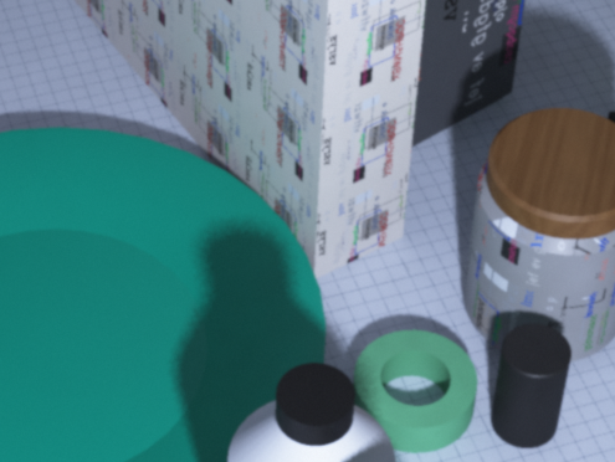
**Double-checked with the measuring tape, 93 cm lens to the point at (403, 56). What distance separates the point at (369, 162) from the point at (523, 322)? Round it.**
I get 10 cm.

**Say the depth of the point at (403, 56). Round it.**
According to the information above, 93 cm.

